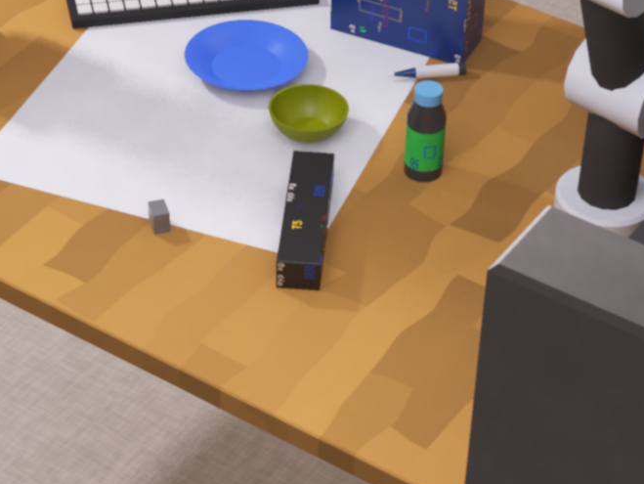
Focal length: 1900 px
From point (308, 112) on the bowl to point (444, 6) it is 0.7 feet.
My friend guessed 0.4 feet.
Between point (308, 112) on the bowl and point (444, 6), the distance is 0.7 feet.
